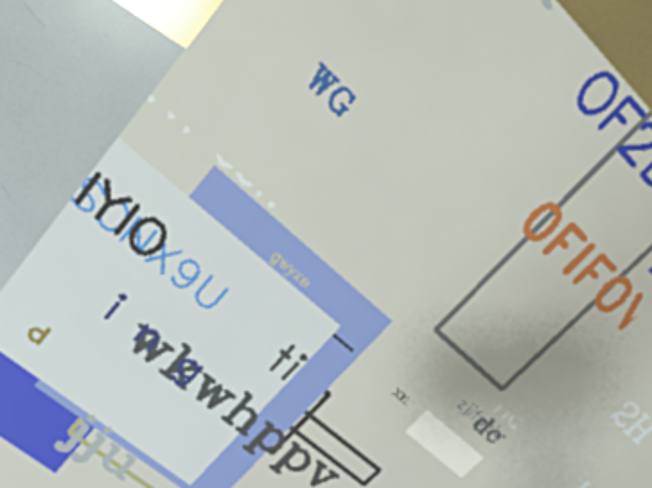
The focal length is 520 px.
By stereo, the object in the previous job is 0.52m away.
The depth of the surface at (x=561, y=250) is 0.151m.
